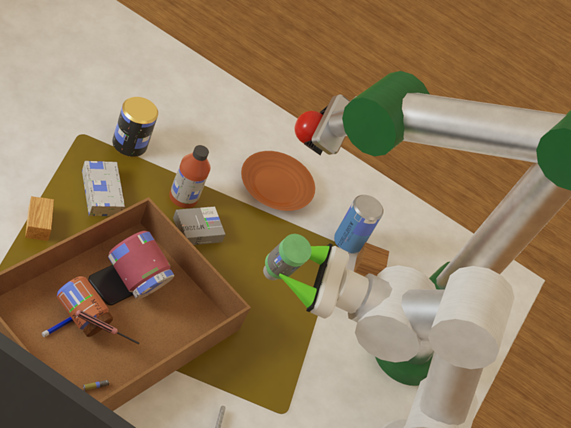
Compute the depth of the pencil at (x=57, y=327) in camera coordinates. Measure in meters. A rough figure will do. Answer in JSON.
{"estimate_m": 2}

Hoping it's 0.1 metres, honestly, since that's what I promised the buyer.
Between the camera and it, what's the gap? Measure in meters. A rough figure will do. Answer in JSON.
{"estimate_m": 2}

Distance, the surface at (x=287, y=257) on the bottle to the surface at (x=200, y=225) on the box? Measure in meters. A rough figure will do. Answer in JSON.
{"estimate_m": 0.5}

